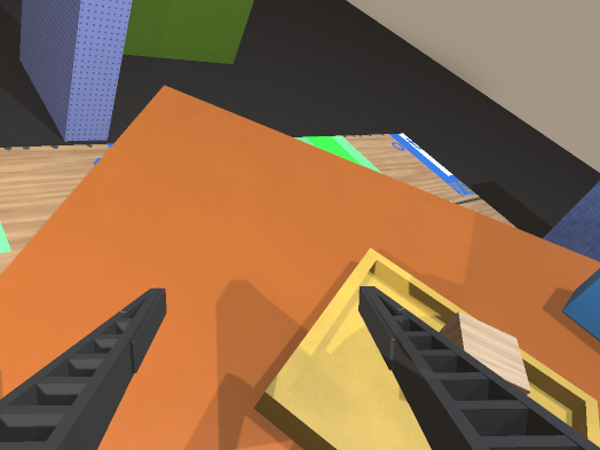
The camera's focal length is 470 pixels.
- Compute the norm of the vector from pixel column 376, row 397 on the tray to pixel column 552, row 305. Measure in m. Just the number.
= 0.184
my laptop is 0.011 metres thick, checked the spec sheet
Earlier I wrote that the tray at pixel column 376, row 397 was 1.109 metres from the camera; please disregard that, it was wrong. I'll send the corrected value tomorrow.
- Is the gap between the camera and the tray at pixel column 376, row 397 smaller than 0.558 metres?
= yes
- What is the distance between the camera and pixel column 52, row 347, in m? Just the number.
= 0.159
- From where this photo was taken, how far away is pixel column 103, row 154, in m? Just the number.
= 0.254
